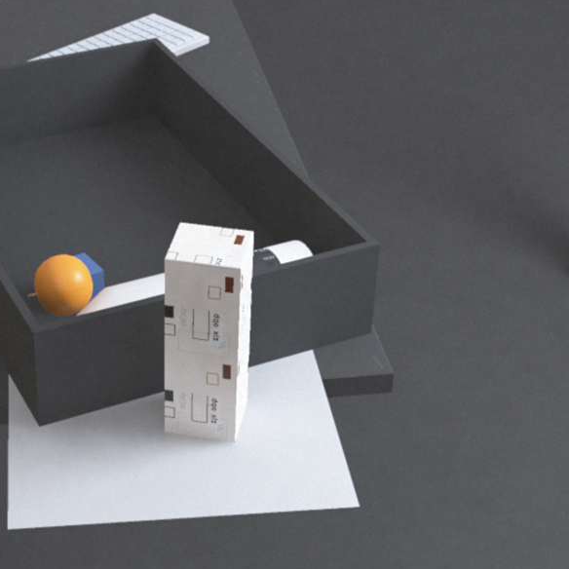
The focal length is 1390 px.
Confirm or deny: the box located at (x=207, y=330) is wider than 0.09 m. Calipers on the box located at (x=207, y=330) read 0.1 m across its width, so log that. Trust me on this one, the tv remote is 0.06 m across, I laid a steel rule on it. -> Yes.
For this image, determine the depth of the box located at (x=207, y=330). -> It's 1.61 m away.
